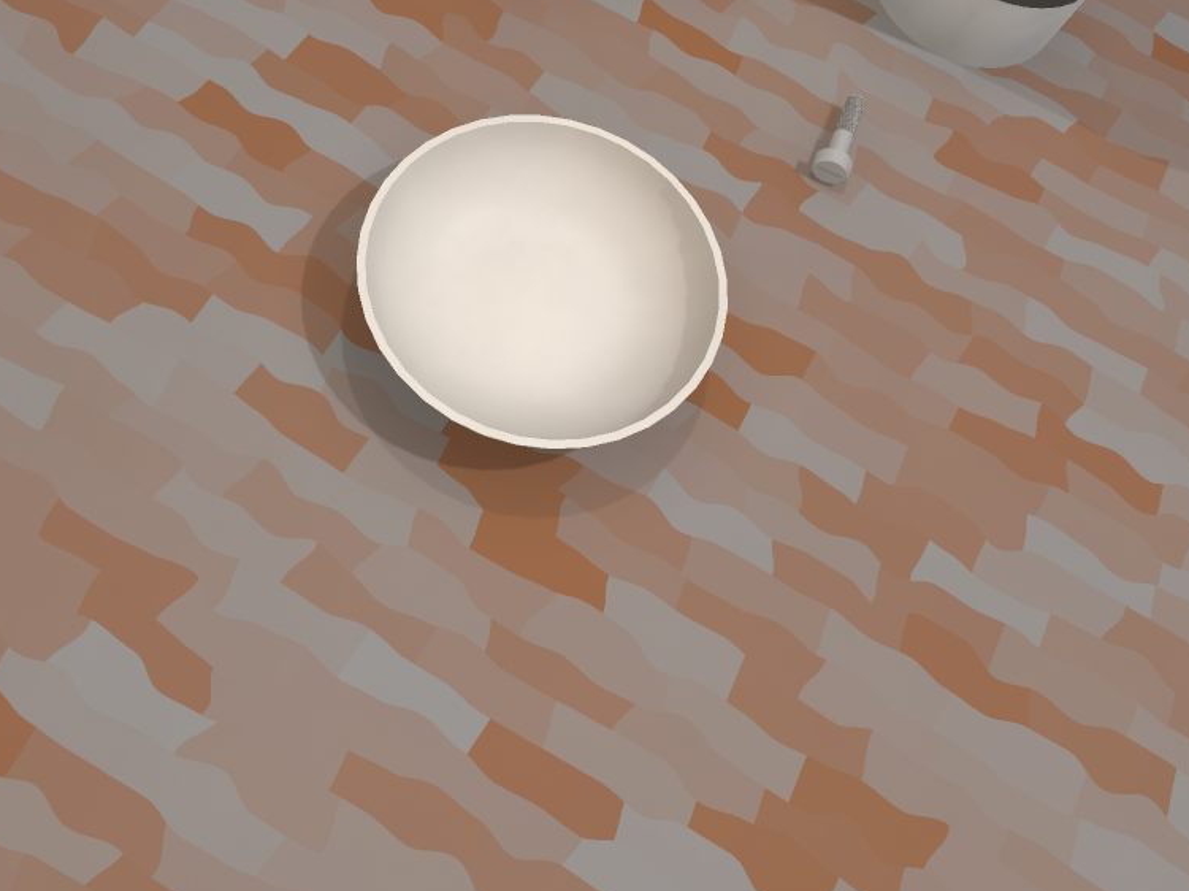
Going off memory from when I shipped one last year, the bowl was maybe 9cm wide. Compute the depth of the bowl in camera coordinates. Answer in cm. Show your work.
Actual size ~ 13.1 cm
Edge pixels: (359, 282), (726, 282)
Size in the image = 726 - 359 = 367 px
Focal length ~ 1150 px
Depth = focal length * actual size / size in the image = 1150 * 13.1 / 367 = 41.0 cm
